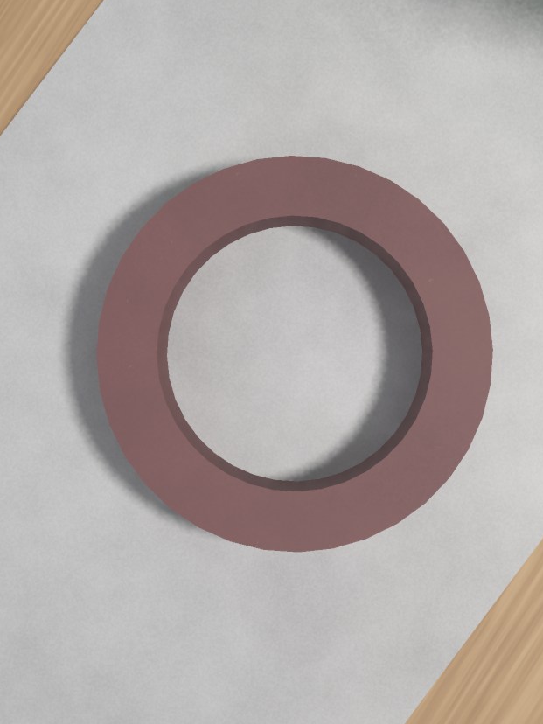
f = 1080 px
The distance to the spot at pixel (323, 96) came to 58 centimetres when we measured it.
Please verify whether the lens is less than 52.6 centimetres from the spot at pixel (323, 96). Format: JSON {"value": false}
